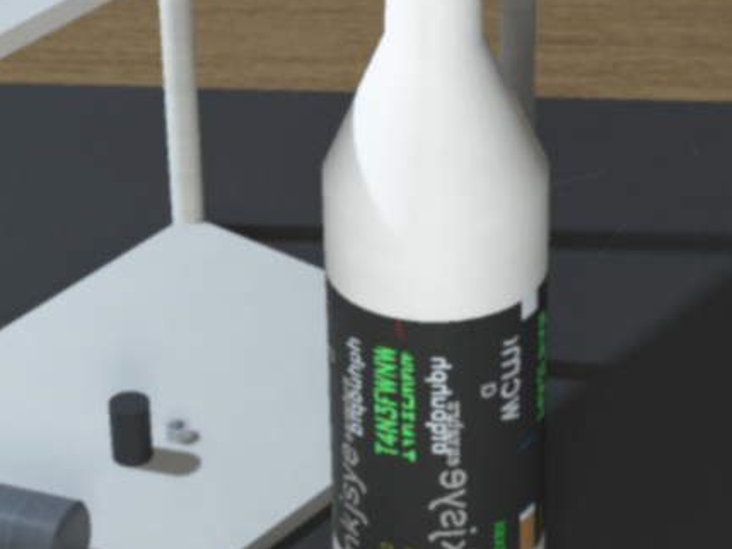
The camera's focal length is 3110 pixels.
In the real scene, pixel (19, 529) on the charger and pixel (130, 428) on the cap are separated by 8.1 cm, point to point.
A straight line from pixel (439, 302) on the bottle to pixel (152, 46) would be 224.4 cm long.
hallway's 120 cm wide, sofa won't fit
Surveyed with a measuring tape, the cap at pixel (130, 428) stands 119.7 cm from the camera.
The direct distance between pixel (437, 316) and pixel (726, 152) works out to 42.6 cm.
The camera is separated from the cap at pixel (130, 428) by 119.7 cm.
